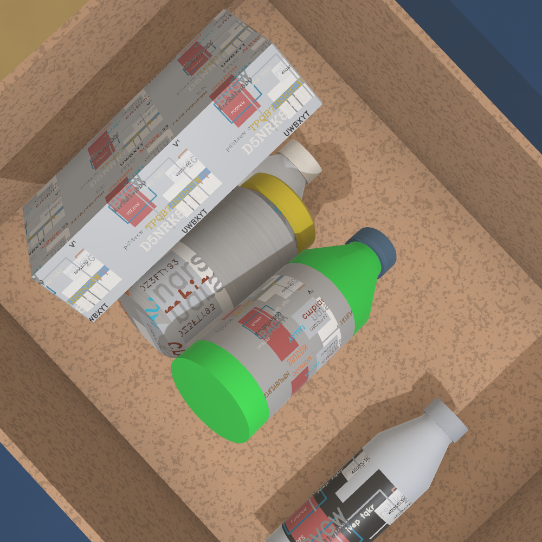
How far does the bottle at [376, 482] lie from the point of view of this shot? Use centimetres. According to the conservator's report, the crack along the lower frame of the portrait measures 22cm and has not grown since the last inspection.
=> 52cm
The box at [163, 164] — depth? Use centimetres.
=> 40cm
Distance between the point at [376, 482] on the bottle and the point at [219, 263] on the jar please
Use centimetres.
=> 19cm
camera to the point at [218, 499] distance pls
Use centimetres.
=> 56cm
